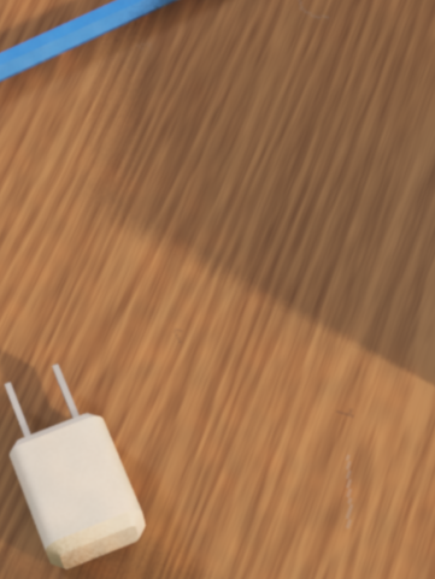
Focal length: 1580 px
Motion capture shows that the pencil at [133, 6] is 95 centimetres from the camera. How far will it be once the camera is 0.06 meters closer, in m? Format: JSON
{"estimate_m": 0.89}

